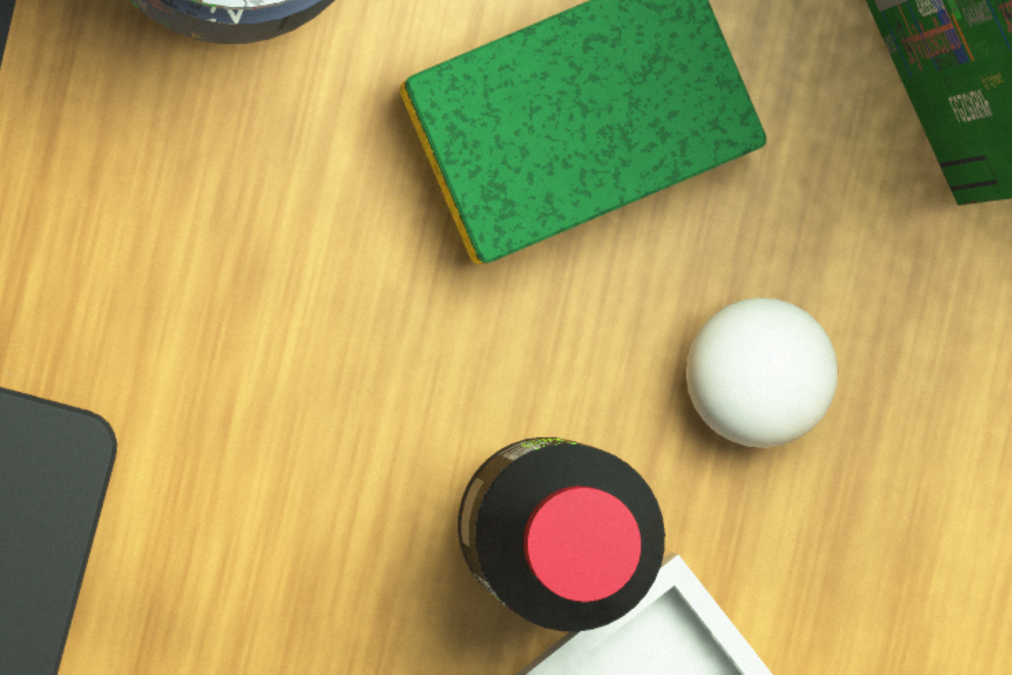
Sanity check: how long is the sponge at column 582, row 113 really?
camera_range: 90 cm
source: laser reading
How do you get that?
Distance ≈ 90.0 cm, as given
Opposite edges: (435, 175), (729, 51)
Size in the image = √((729 - 435)² + (175 - 51)²) = 319 px
Focal length ≈ 4440 px
Actual size = distance × size in the image / focal length = 90.0 × 319 / 4440 = 6.5 cm
